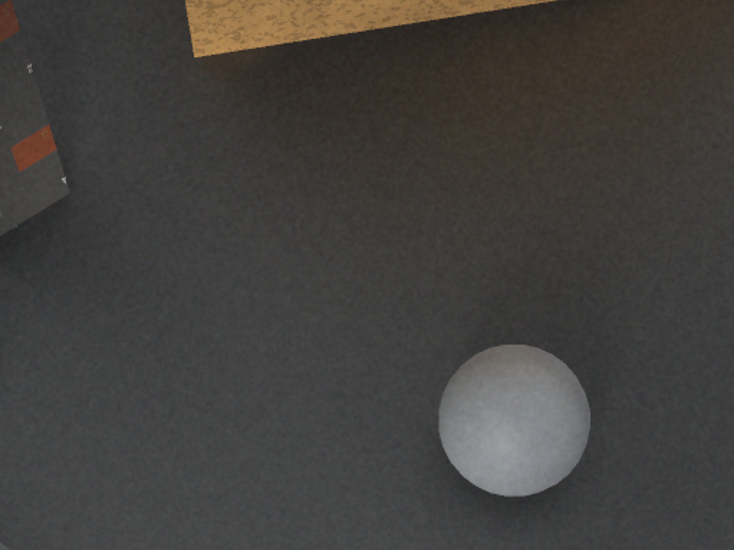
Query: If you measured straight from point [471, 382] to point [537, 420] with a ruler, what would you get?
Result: 0.034 m.
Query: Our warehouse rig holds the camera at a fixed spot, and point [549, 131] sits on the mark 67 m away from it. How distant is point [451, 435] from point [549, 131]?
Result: 0.182 m.
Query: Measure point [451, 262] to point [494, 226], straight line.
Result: 0.028 m.
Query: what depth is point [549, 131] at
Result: Roughly 1.094 m. The 67 m figure must have the wrong number or unit.
